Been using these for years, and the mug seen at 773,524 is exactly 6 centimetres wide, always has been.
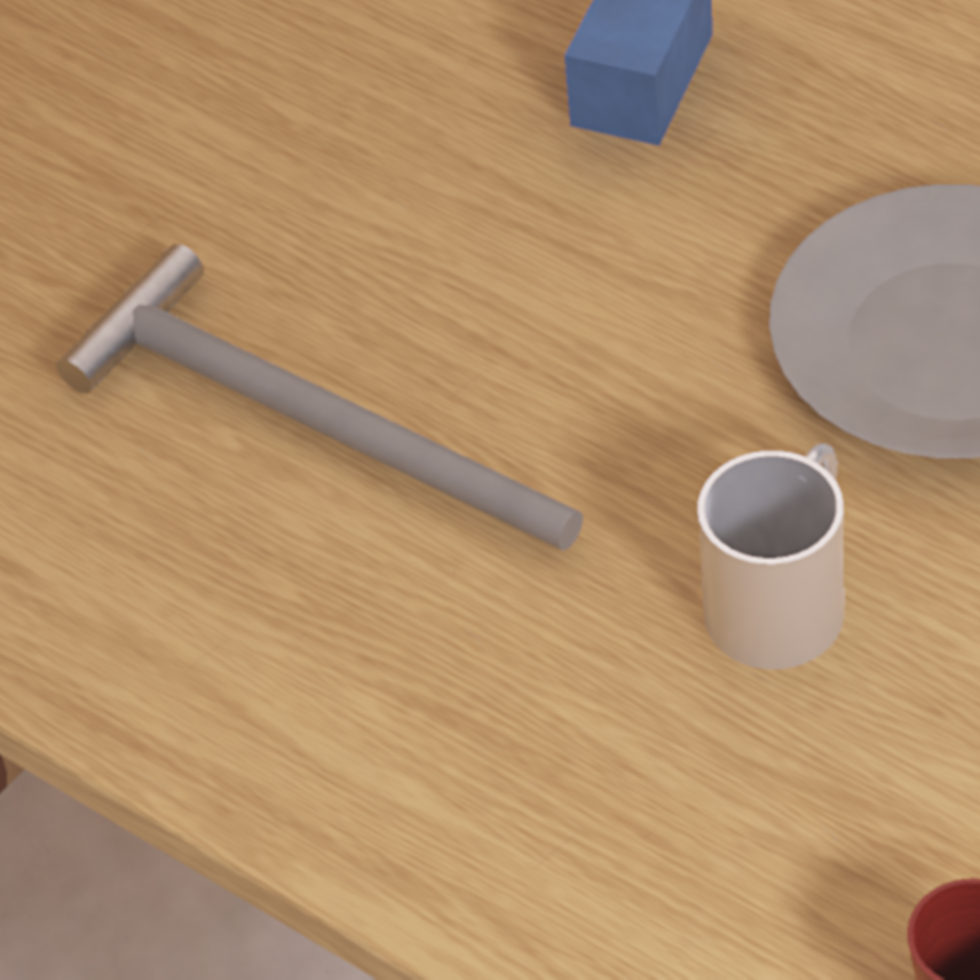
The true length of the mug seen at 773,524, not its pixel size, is 9 centimetres.
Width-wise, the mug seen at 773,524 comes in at 6 centimetres.
